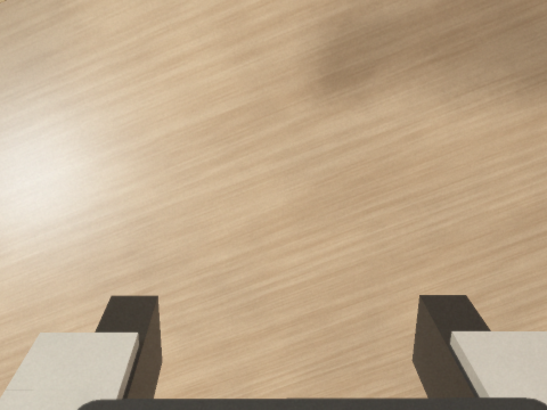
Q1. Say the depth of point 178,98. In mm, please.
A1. 280 millimetres.

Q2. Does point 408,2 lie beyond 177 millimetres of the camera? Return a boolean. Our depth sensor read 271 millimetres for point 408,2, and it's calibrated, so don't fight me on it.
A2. True.

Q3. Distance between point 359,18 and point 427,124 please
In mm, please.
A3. 62 millimetres.

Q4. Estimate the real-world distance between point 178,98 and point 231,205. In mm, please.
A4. 60 millimetres.

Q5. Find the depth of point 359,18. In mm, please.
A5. 272 millimetres.

